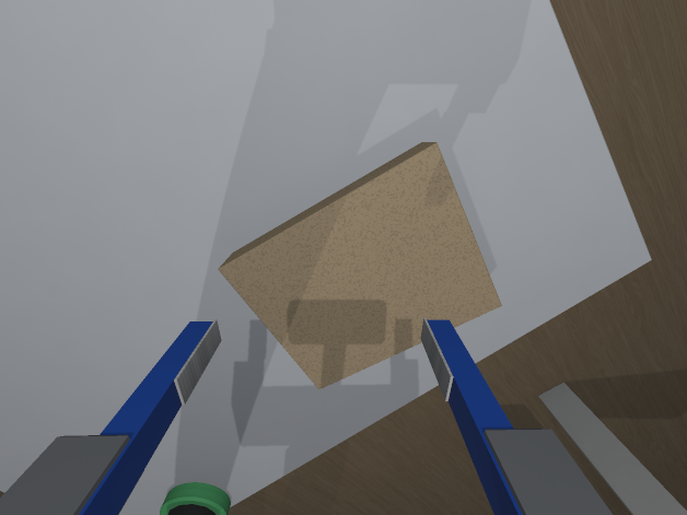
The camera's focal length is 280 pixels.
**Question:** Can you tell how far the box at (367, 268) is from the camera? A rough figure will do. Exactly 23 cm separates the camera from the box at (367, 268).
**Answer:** 23 cm

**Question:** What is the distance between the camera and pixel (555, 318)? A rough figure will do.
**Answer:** 123 cm

